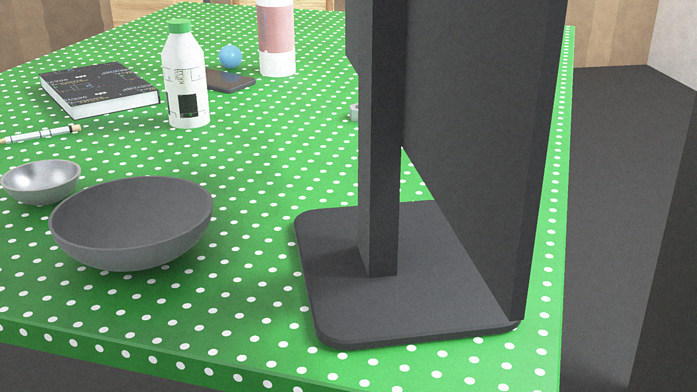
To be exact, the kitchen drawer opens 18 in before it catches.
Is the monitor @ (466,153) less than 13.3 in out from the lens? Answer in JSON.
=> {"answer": false}
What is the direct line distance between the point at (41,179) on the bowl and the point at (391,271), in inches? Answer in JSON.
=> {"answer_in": 16.9}
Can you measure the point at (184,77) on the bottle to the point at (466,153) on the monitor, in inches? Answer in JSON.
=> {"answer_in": 23.8}
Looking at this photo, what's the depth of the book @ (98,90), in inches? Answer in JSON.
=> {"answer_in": 40.6}
